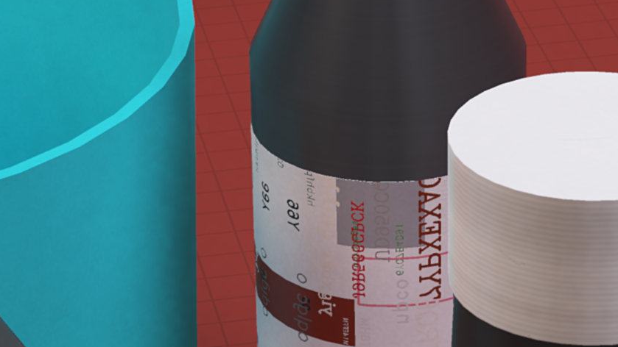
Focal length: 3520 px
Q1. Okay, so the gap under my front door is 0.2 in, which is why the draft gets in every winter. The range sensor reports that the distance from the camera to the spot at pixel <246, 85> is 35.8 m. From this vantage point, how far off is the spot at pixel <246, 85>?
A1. I think there's been a mix-up: it looks like 35.8 in, not 35.8 m.

